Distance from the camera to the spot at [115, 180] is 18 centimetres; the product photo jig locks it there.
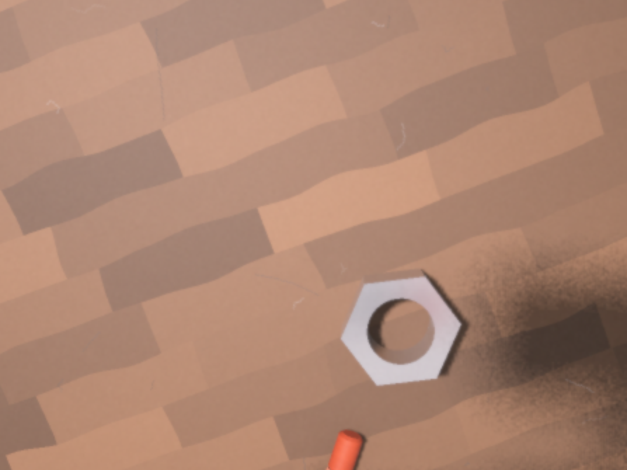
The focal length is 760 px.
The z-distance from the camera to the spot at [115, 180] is 18 centimetres.
